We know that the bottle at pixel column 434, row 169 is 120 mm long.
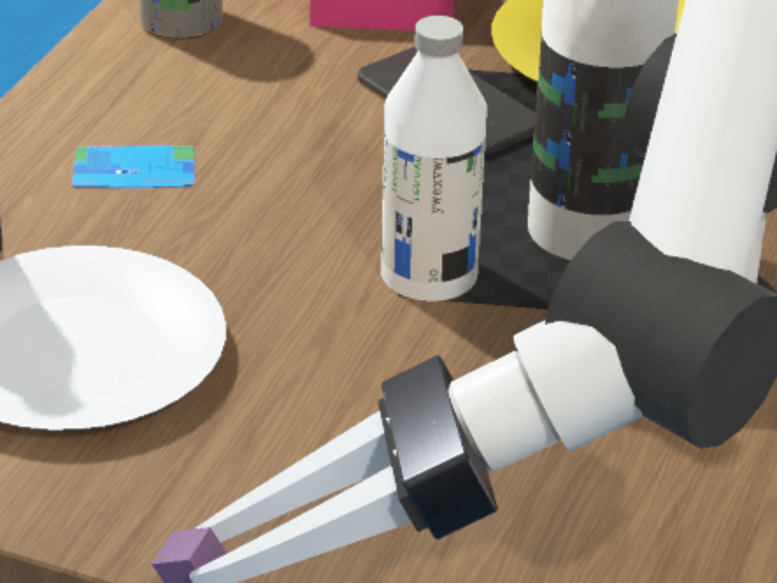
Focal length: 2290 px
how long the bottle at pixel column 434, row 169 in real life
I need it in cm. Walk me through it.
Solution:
True size = 12.0 cm (as stated)
Answer: 12.0 cm
